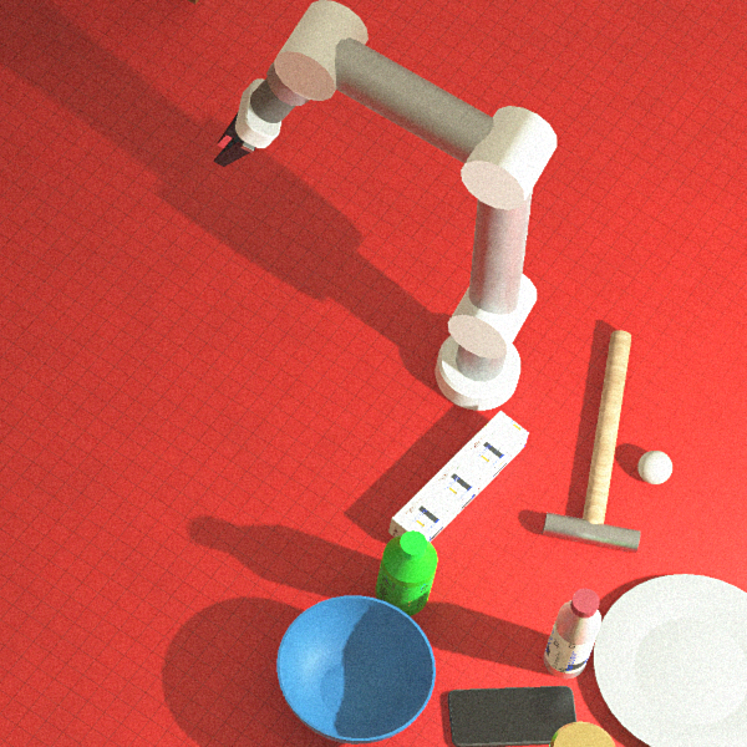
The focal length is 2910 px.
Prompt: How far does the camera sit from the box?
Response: 3.35 m.

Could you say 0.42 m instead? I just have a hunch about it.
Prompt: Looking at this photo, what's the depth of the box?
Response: 3.35 m.

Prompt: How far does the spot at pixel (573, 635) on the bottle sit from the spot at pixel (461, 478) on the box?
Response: 0.26 m.

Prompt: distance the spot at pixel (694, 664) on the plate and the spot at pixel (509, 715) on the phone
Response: 0.23 m.

